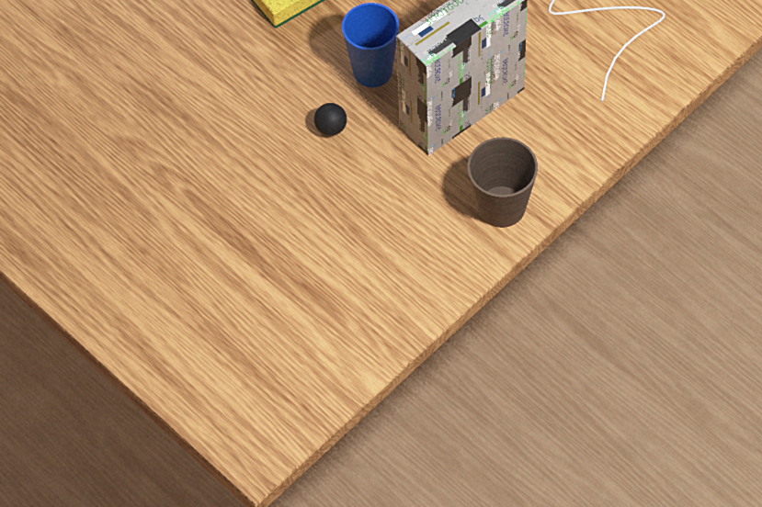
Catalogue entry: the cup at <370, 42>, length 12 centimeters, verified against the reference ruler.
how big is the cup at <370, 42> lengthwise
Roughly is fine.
12 centimeters
